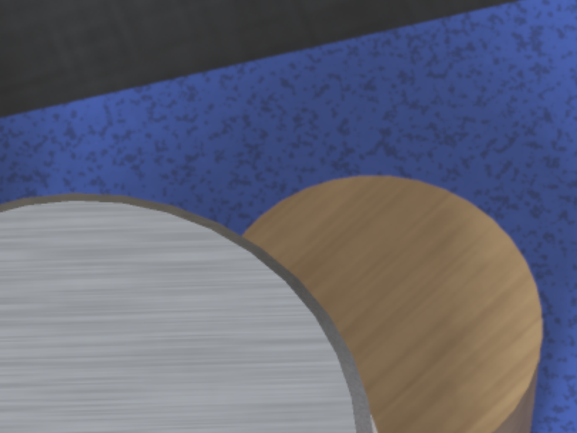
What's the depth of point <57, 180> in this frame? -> about 29.2 inches
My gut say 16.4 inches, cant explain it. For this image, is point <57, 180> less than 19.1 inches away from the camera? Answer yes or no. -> no
